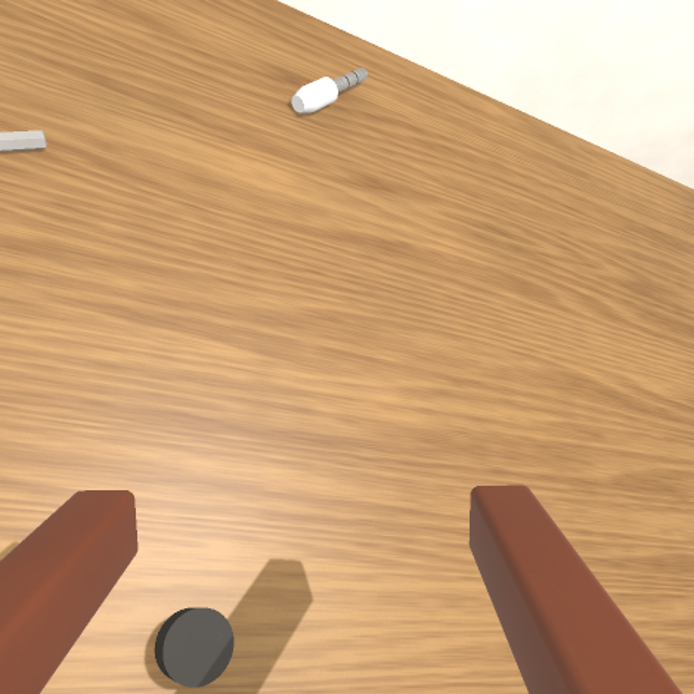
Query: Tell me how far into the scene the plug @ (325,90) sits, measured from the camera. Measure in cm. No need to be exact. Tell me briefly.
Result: The camera sees the plug @ (325,90) at a depth of 28 cm.
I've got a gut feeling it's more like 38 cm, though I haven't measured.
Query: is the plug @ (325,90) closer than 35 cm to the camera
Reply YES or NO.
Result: YES
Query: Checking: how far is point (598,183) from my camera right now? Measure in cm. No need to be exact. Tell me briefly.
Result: Seen from the camera, point (598,183) lies at a depth of 37 cm.
